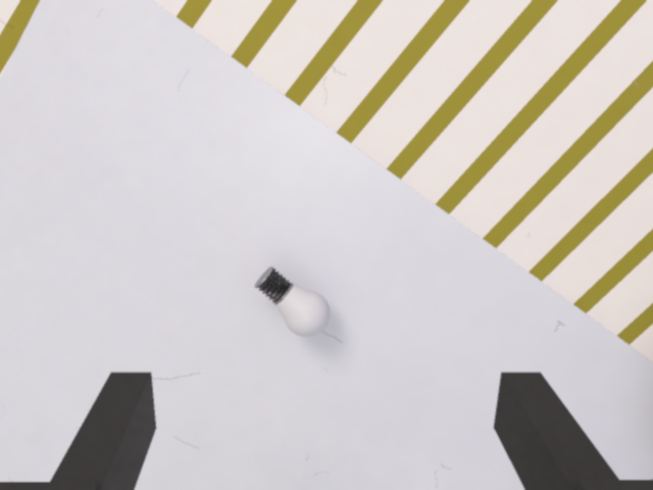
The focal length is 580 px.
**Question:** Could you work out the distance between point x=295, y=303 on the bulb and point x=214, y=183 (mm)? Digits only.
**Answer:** 61

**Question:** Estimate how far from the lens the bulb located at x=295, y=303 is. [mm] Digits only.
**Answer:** 242

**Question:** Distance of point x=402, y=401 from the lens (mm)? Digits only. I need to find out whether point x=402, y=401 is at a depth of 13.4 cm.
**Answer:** 275

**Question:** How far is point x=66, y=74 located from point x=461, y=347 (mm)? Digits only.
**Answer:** 206

